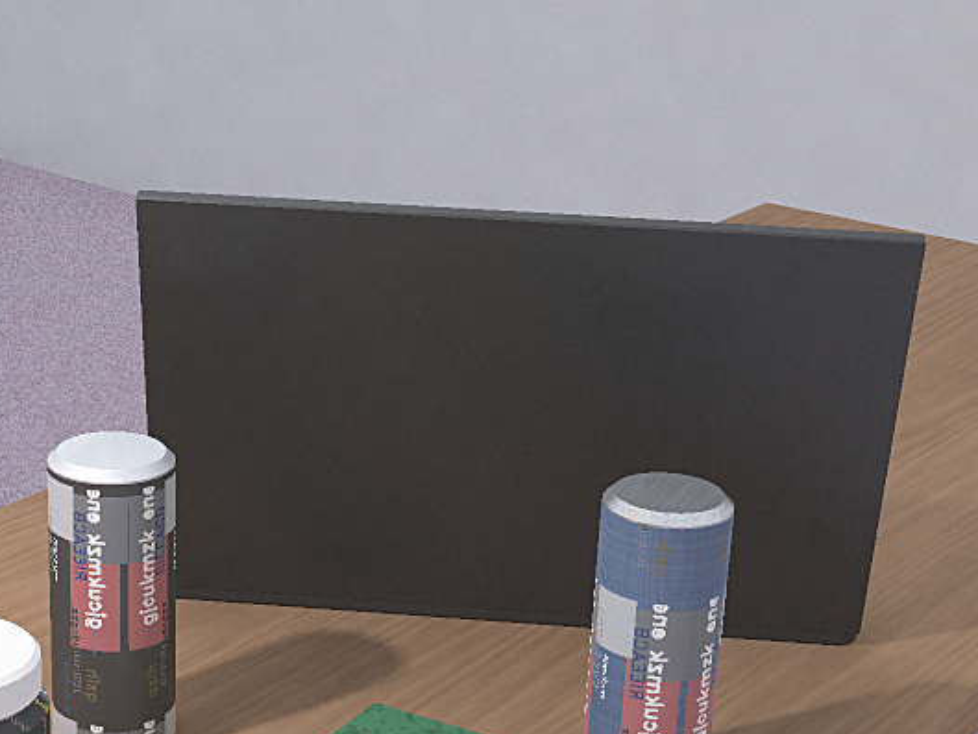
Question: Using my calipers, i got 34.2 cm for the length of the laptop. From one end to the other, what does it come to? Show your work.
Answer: True span = 34.2 cm (given)
Answer: 34.2 cm
